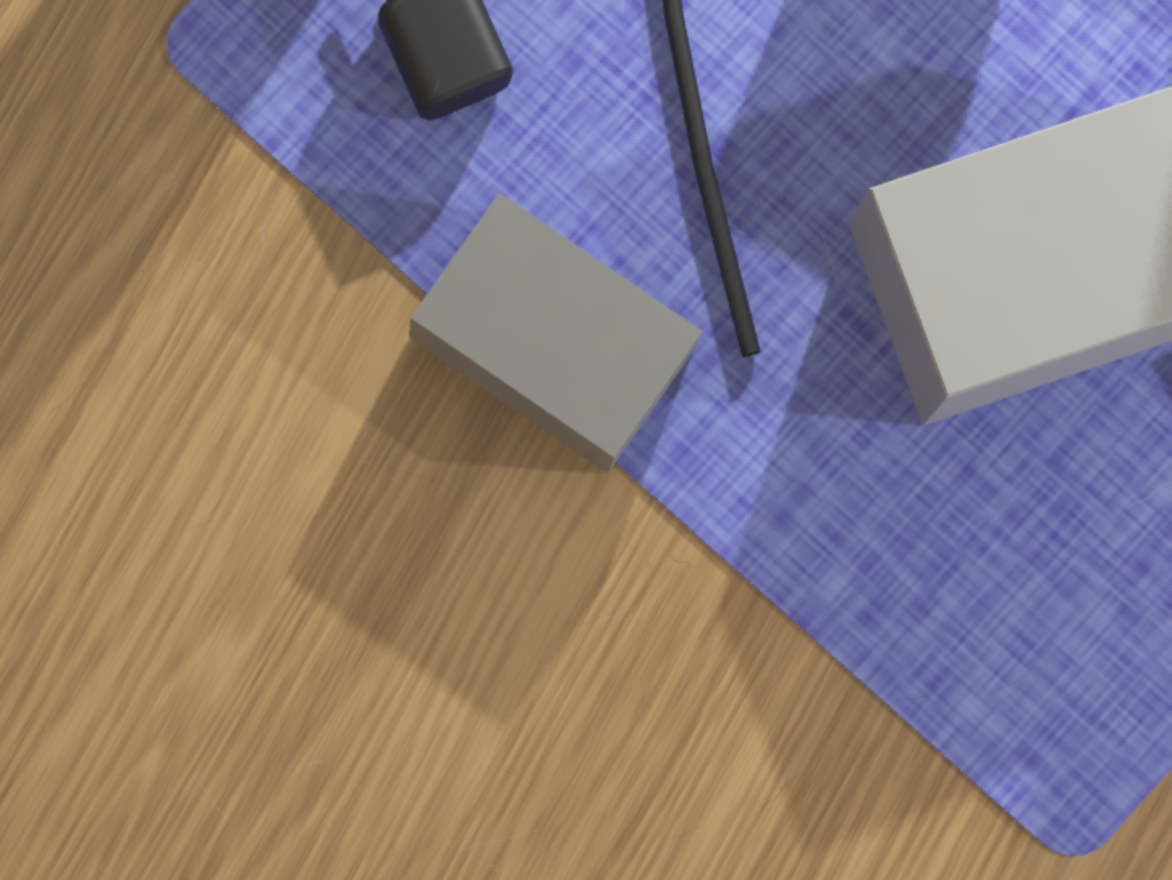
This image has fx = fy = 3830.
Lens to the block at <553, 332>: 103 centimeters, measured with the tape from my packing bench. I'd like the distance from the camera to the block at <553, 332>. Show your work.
Depth ≈ 103.0 cm (as stated)
No estimate is needed, so the answer is 103.0 cm.
